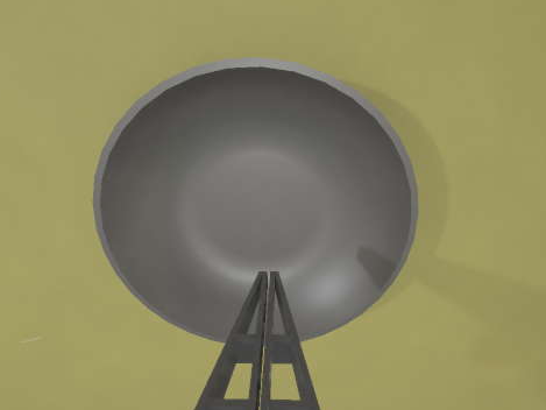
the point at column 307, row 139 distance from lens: 15cm
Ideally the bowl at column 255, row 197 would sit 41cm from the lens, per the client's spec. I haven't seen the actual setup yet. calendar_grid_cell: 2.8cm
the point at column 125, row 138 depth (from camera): 13cm
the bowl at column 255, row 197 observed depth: 16.5cm
